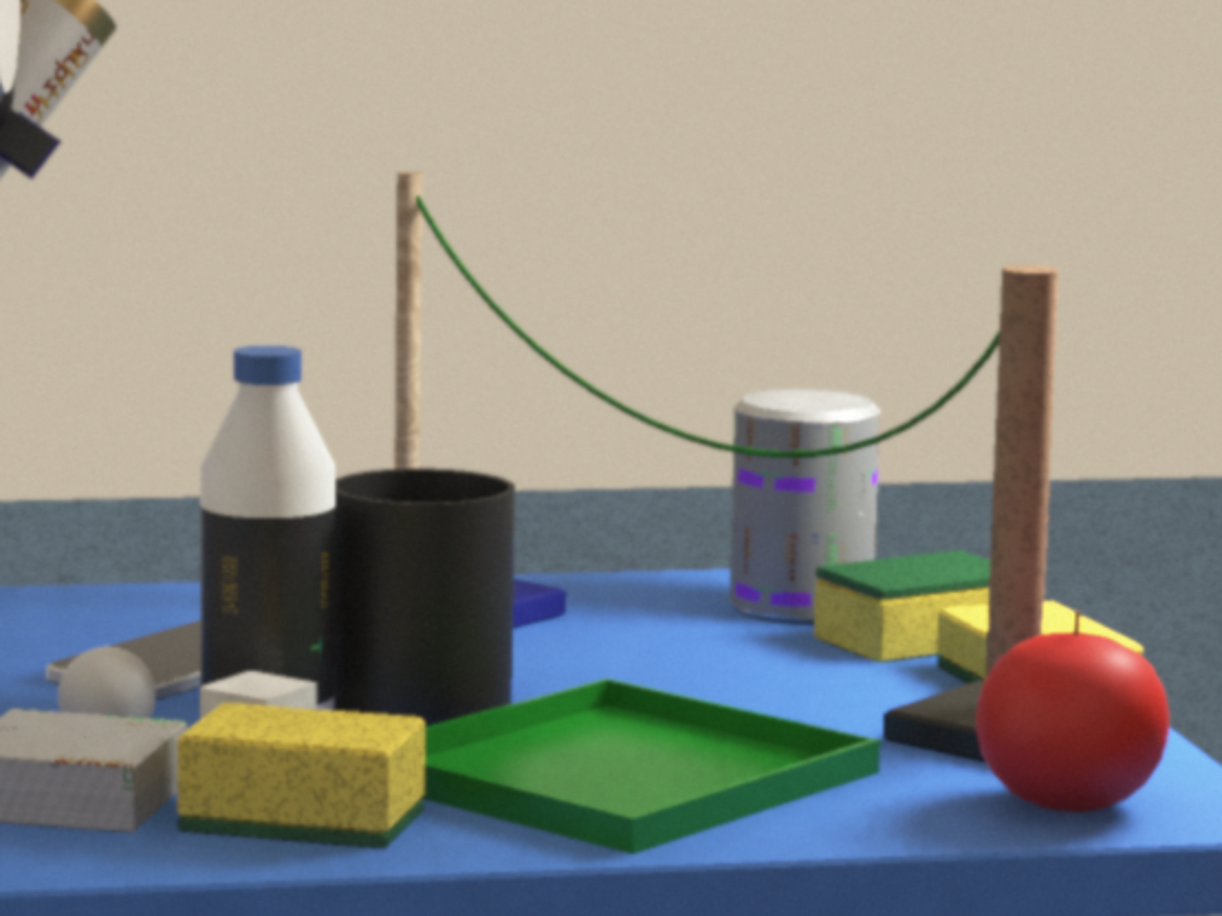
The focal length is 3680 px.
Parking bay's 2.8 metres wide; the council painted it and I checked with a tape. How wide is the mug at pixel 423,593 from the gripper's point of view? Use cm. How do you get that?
Depth ≈ 165.4 cm
Endpoints: (335, 597), (511, 597)
Span in pixels = 511 - 335 = 176 px
Real span = depth · span in pixels / focal length = 165.4 · 176 / 3680 = 7.9 cm
